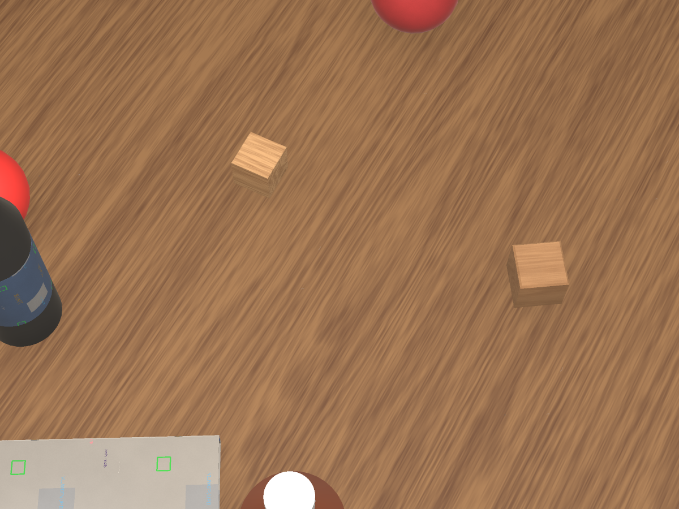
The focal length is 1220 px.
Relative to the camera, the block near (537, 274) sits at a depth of 96 centimetres.
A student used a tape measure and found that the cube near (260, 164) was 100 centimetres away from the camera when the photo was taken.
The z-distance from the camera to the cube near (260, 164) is 100 centimetres.
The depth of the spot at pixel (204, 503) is 89 centimetres.
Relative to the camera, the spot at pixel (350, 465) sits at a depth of 92 centimetres.
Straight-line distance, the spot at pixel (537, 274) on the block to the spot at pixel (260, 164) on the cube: 24 centimetres.
